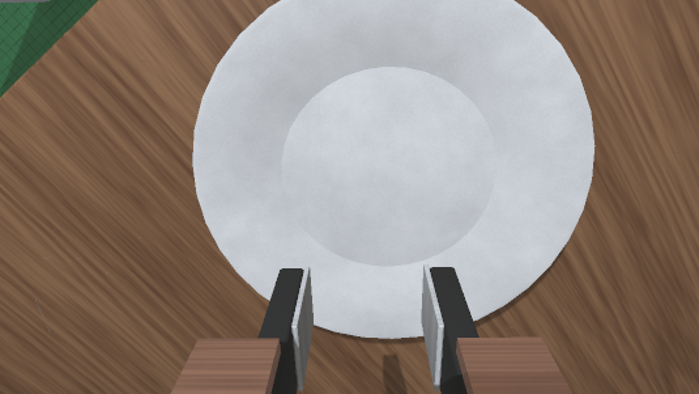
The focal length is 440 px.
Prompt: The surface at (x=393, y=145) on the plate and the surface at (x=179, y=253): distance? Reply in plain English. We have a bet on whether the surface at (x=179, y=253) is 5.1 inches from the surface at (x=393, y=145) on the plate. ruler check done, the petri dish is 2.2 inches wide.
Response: roughly 6.2 inches

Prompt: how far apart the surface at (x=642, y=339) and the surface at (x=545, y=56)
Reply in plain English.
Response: The distance is about 8.6 inches.

